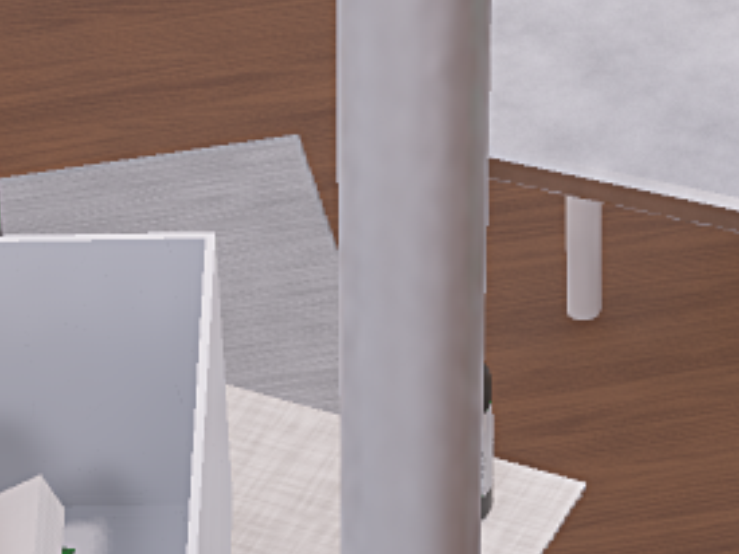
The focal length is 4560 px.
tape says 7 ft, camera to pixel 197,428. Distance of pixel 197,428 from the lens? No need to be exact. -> 7 ft
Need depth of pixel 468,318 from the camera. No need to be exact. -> 6 ft
